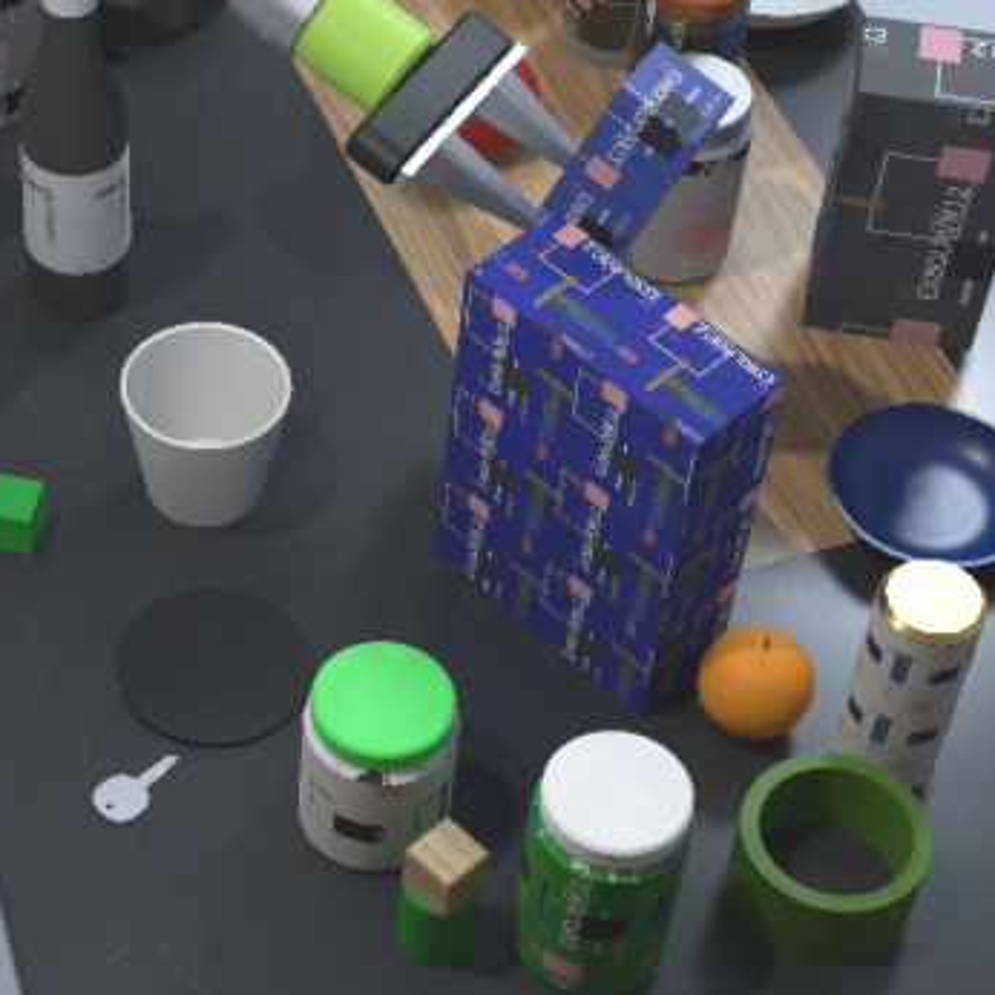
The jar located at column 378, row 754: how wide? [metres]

~0.07 m

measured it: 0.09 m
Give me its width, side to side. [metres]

0.09 m

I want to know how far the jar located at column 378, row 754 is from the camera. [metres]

~1.78 m

